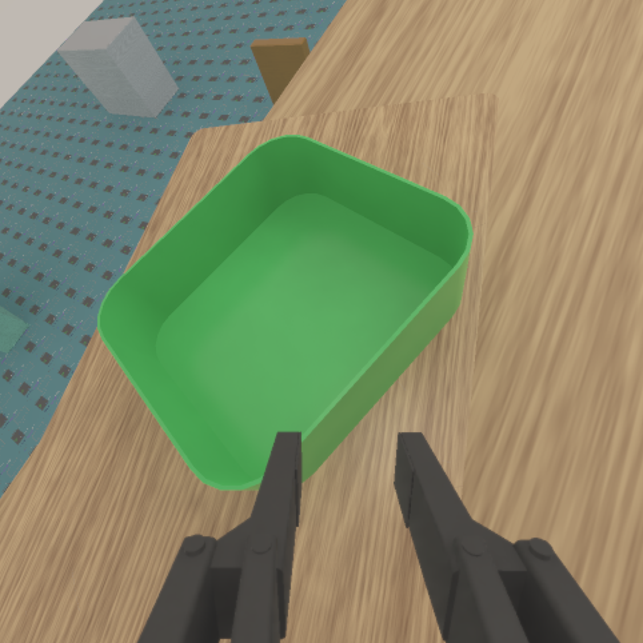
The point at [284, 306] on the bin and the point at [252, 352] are 48 millimetres apart.
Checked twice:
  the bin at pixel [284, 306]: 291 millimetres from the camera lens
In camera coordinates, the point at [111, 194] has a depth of 2139 millimetres.
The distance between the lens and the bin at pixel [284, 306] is 291 millimetres.
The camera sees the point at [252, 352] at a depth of 279 millimetres.
